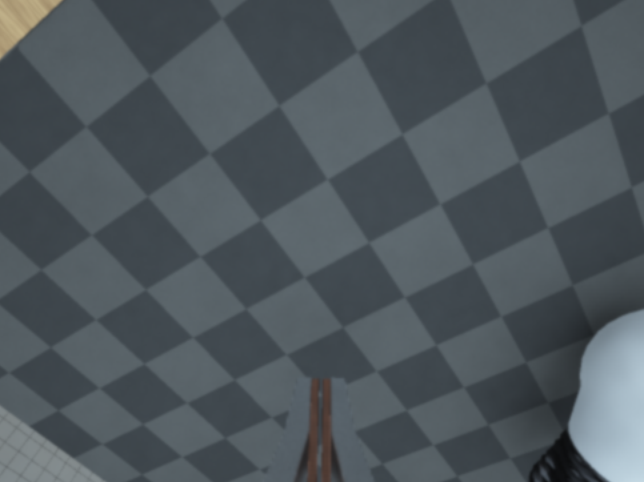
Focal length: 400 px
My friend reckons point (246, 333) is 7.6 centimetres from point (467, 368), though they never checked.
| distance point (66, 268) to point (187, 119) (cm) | 6.1 |
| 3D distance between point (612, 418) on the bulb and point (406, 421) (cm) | 6.5 |
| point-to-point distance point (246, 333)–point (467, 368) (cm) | 7.4 |
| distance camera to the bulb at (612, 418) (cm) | 10.1 |
